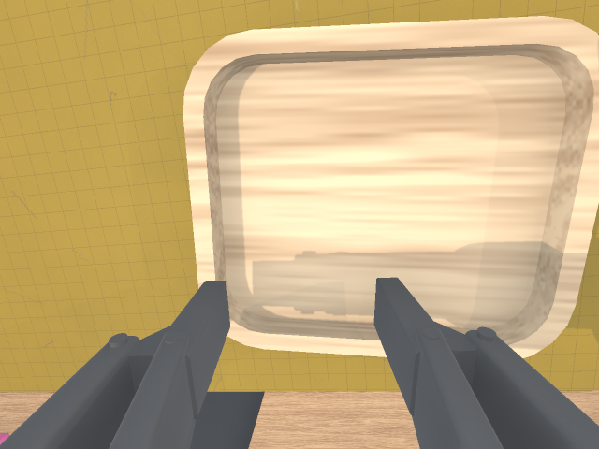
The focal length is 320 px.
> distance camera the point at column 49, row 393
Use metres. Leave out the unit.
1.083
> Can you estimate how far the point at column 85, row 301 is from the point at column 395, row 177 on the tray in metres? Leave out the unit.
0.164
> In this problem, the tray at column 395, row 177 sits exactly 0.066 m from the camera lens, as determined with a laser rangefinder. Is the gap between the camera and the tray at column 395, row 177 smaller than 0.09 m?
Yes.
